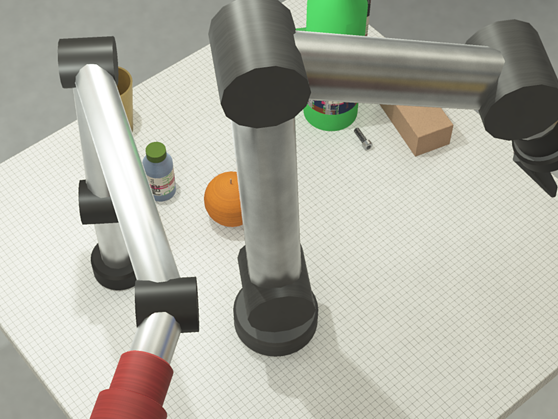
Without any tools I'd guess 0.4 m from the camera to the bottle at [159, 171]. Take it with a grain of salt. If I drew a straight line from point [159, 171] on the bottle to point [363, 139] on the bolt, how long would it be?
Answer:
My estimate is 0.3 m.
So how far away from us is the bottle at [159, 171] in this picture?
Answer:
Roughly 1.6 m from the viewpoint.
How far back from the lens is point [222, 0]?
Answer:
2.8 m from the camera.
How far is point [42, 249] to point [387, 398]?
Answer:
I'd say 0.5 m.
